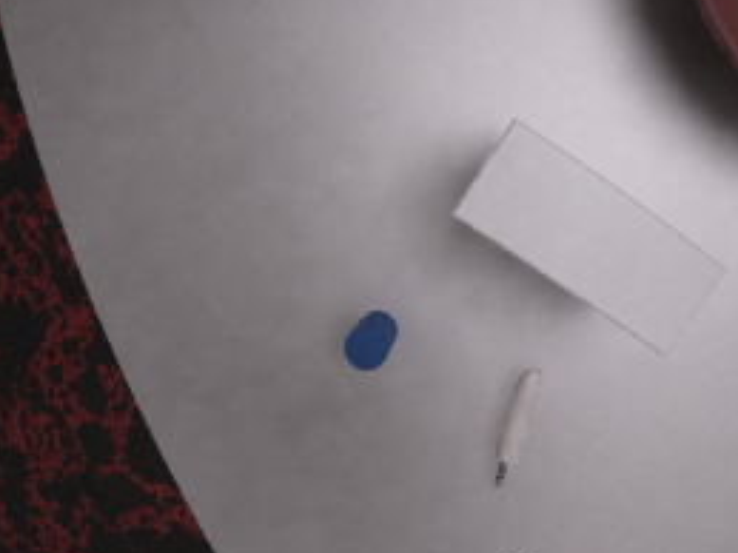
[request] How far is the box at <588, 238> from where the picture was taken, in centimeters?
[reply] roughly 17cm
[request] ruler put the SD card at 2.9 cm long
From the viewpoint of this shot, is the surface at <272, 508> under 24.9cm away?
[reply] nope
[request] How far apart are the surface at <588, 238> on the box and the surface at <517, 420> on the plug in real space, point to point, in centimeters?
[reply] roughly 11.6cm
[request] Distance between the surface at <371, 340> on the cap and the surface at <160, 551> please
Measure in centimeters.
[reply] roughly 100.8cm
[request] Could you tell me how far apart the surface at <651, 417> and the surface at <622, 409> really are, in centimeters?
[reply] roughly 1.4cm
